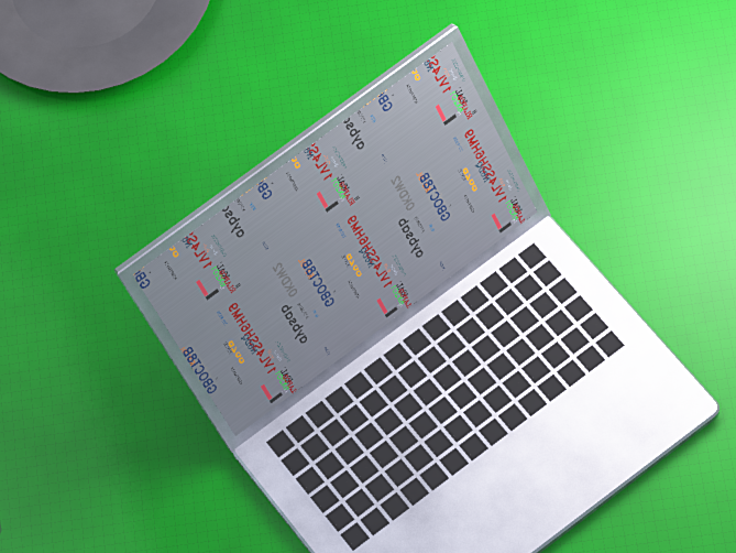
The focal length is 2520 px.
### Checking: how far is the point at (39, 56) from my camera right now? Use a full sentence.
The point at (39, 56) sits 209 centimetres from the camera.

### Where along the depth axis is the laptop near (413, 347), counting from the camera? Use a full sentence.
Relative to the camera, the laptop near (413, 347) sits at a depth of 196 centimetres.

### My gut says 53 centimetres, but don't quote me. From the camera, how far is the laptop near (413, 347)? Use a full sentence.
The laptop near (413, 347) is at a depth of 196 centimetres.

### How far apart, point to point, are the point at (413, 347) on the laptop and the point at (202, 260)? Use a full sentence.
A string stretched from the point at (413, 347) on the laptop to the point at (202, 260) would measure 20 centimetres.

